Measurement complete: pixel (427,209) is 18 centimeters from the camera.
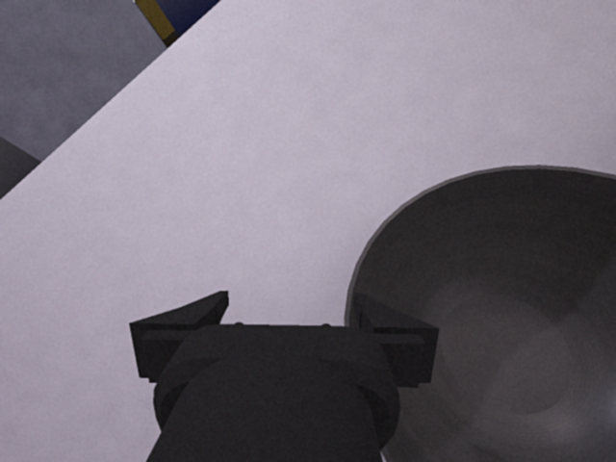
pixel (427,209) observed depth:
18 centimeters
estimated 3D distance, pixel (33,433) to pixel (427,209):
38.5 centimeters
